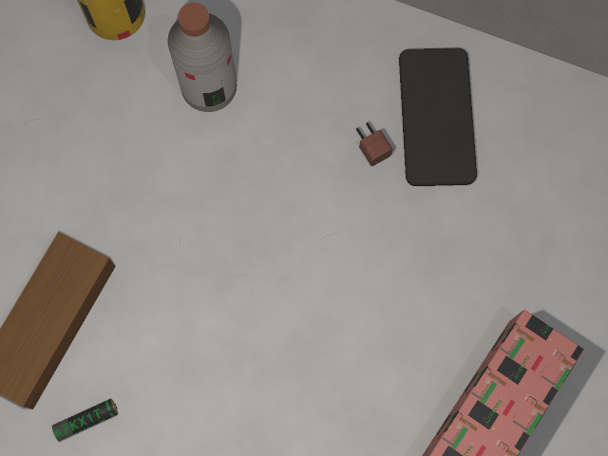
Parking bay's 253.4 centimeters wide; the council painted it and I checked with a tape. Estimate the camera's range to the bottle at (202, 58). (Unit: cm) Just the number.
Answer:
98.9
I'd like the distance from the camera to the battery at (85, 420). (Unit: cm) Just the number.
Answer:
100.7
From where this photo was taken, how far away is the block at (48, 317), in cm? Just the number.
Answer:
101.3
